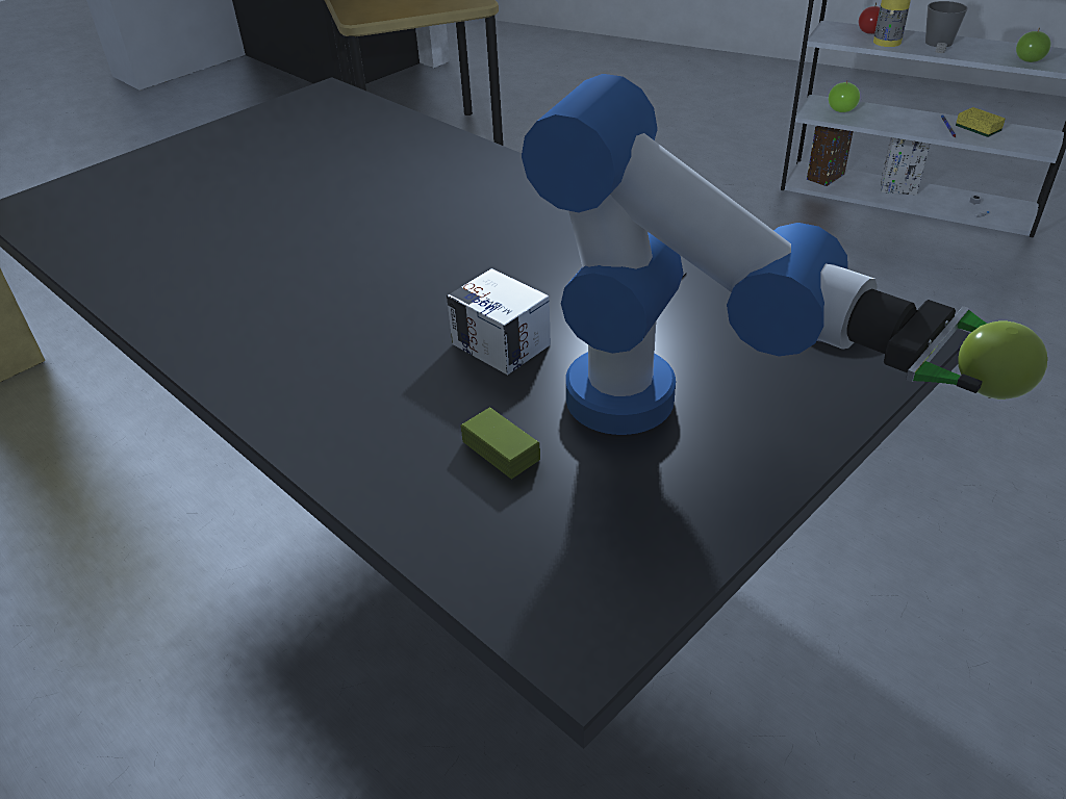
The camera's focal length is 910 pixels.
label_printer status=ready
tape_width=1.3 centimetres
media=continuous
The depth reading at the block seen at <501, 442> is 90.2 centimetres.
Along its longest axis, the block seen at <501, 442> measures 8 centimetres.
